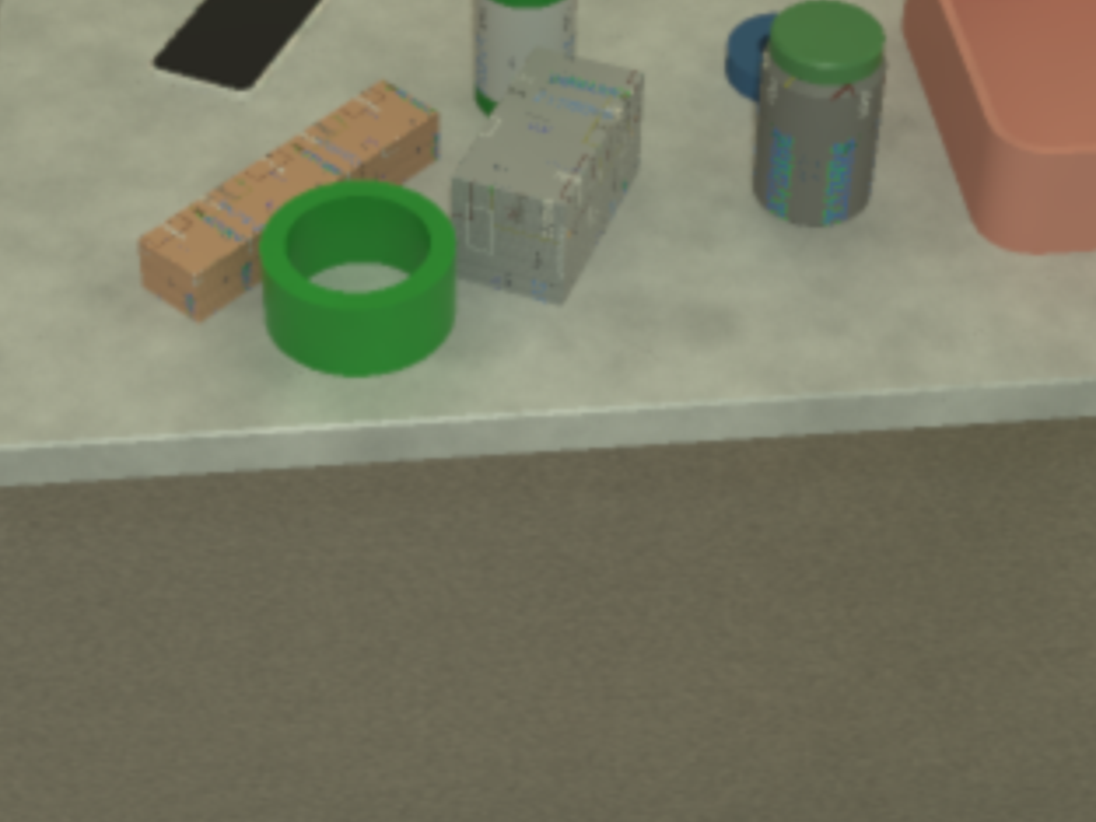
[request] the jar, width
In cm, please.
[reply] 6
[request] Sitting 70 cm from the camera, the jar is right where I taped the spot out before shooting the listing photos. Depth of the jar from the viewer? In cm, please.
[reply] 70
